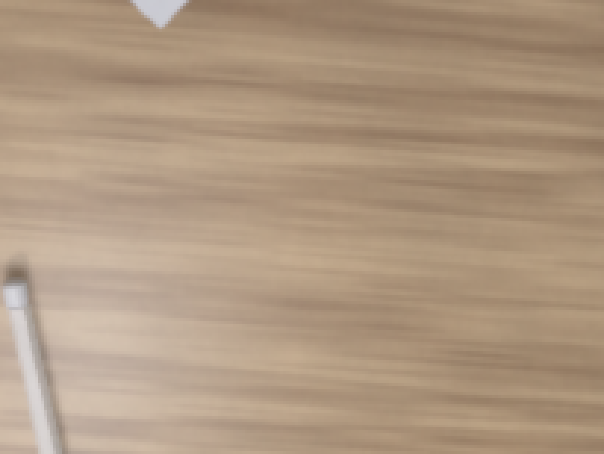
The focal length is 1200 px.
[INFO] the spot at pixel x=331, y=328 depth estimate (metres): 0.408
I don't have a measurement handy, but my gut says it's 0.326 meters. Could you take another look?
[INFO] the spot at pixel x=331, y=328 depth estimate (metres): 0.408
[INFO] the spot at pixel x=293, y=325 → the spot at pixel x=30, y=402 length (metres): 0.092
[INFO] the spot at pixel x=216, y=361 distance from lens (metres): 0.408
